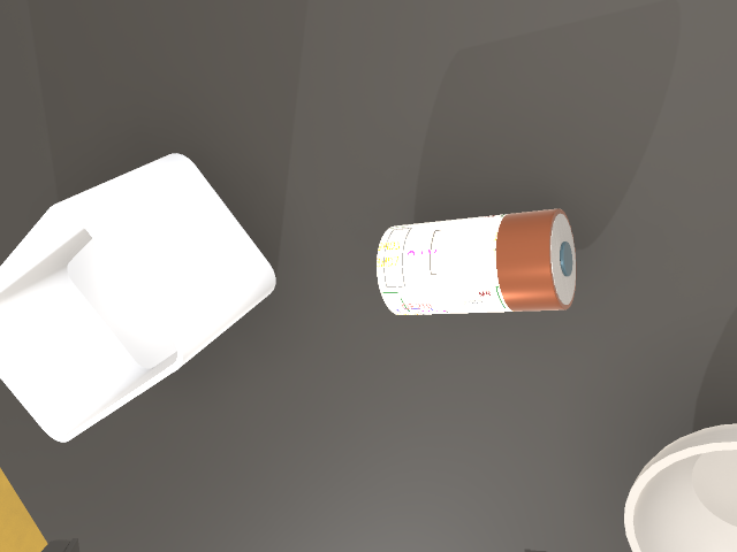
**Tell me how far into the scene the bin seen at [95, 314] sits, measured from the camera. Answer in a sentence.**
The bin seen at [95, 314] sits 0.368 meters from the camera.

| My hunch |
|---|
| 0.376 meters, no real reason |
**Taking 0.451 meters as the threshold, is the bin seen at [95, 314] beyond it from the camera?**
nope

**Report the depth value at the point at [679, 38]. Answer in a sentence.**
The z-distance from the camera to the point at [679, 38] is 0.196 meters.

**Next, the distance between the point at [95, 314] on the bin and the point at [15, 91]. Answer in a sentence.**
The 3D distance between the point at [95, 314] on the bin and the point at [15, 91] comes to 0.118 meters.

